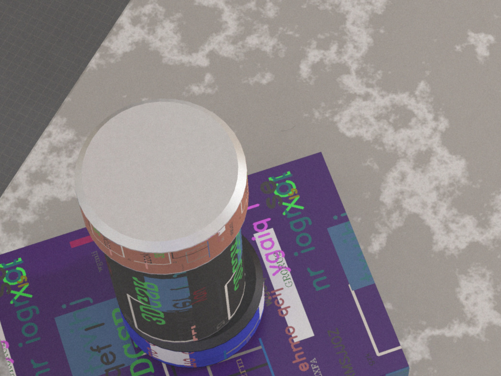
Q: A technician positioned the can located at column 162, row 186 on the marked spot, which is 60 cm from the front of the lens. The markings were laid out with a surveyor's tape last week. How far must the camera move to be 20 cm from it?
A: 40 cm
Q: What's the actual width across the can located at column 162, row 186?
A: 6.4 cm
